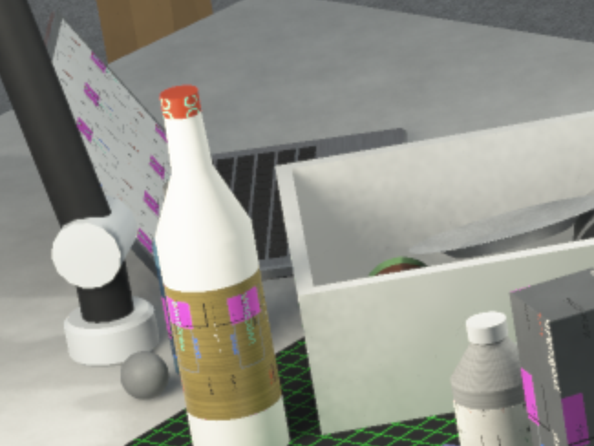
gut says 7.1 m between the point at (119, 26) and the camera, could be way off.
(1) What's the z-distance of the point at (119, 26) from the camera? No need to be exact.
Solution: 5.6 m
